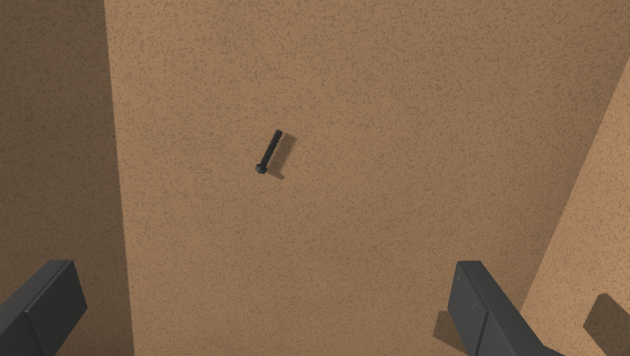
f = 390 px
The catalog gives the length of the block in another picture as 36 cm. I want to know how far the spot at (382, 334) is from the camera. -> 20.4 cm
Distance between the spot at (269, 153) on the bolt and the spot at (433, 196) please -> 7.4 cm
